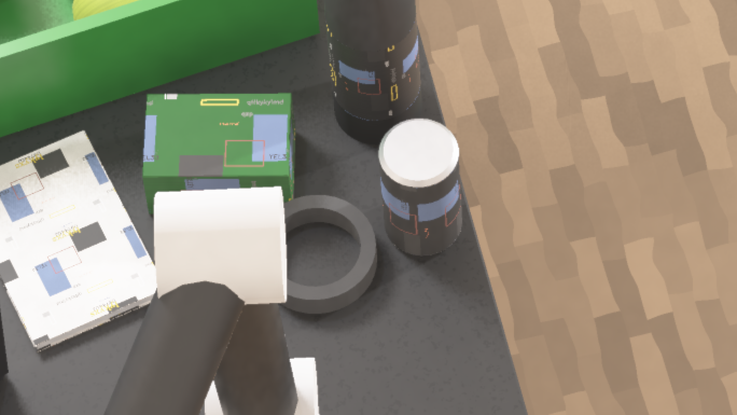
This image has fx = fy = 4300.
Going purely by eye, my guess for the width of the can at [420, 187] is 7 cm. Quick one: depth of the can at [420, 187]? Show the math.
Actual span: about 6.4 cm
Edges: (381, 189), (459, 185)
Span in the image = sqrt((459 - 381)^2 + (189 - 185)^2) = 78 px
Distance = focal length * actual span / span in the image = 4300 * 6.4 / 78 = 352.8 cm
